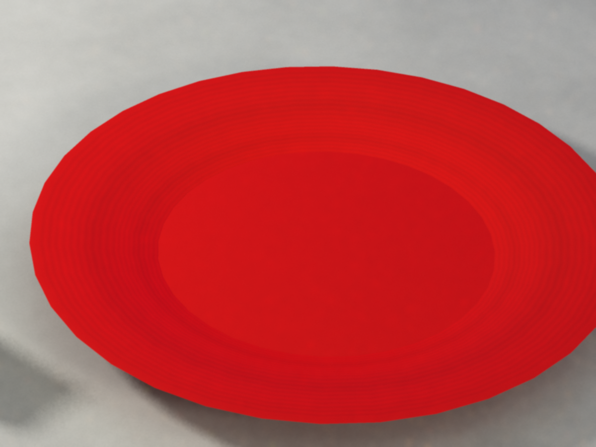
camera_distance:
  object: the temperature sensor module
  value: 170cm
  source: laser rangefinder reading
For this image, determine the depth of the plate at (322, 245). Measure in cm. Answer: 74
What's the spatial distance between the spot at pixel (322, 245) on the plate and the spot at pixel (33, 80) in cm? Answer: 18.9
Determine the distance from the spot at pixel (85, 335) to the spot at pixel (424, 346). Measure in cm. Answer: 13
